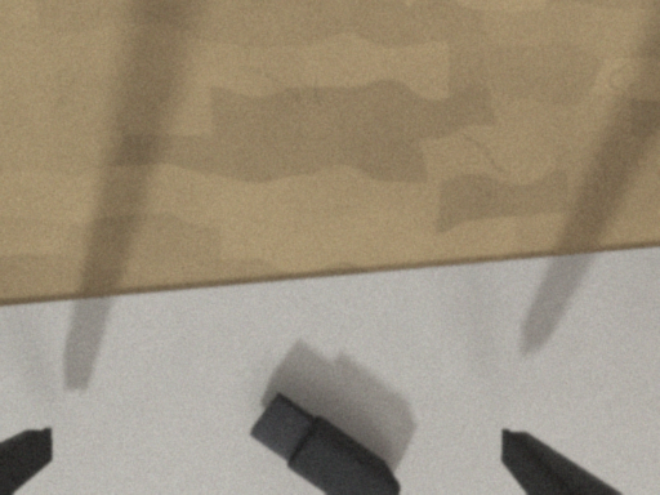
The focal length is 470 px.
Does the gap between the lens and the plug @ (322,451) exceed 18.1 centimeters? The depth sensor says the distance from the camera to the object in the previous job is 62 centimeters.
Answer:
no
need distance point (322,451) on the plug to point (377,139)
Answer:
8 centimeters
